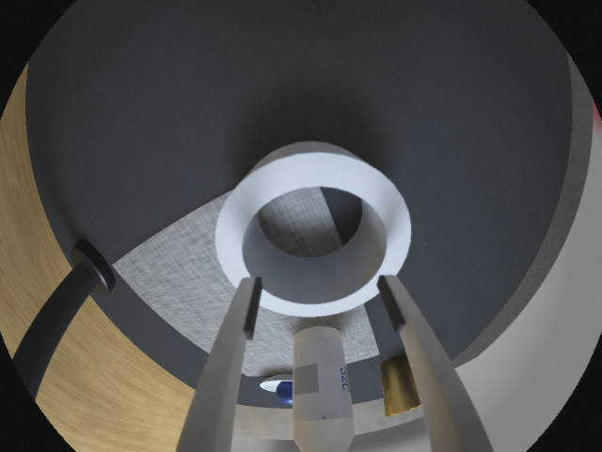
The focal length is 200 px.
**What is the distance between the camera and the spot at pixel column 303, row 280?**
~137 mm

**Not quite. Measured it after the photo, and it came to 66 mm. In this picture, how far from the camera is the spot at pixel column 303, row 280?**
66 mm

